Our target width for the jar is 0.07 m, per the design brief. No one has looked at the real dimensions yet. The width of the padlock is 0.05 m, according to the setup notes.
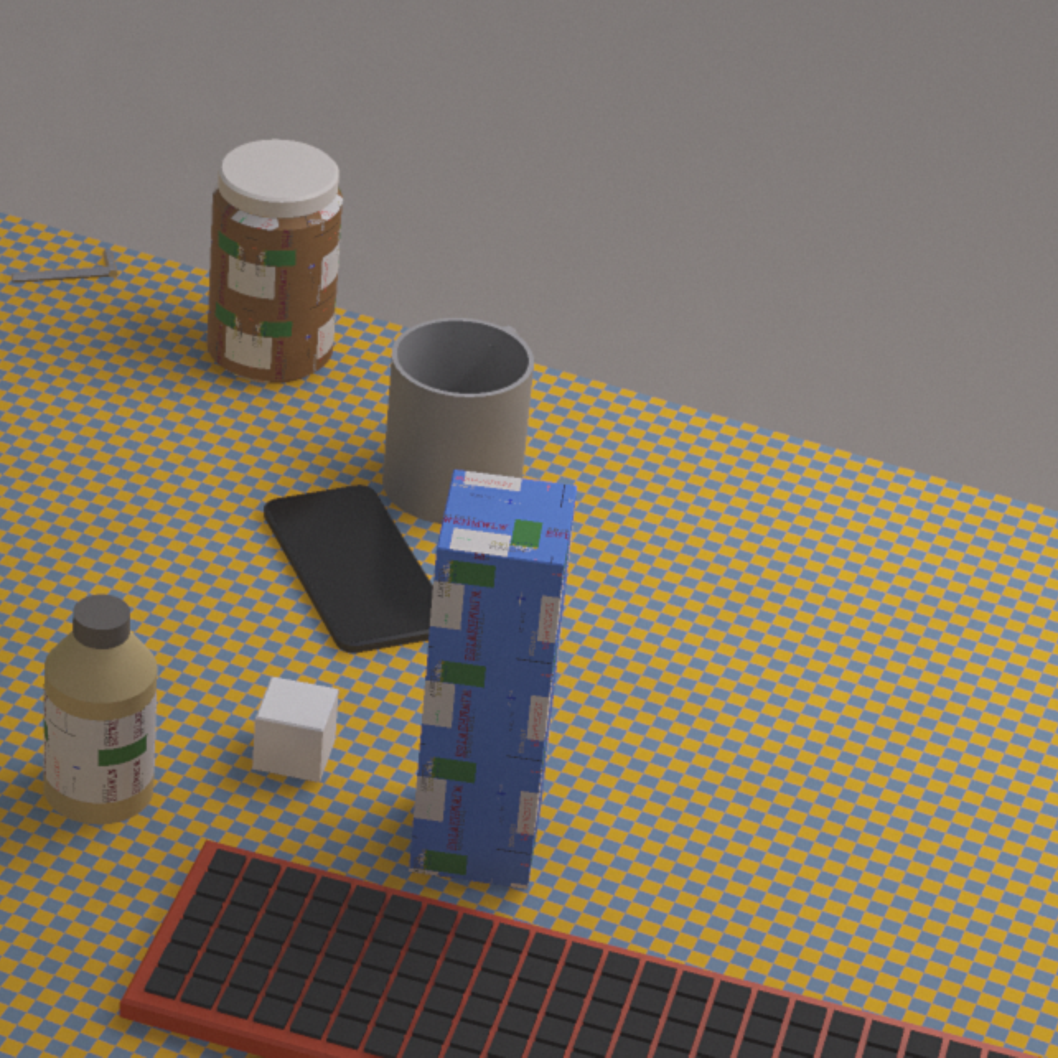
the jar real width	0.08 m
